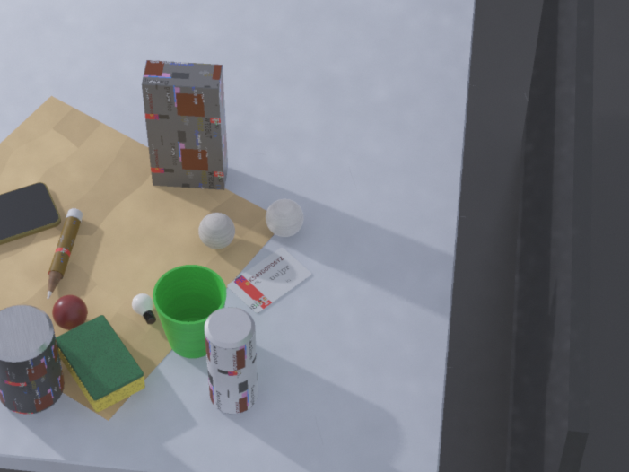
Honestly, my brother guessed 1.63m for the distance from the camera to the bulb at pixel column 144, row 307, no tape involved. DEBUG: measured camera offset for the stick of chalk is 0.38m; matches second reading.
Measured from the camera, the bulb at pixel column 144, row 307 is 1.86m away.
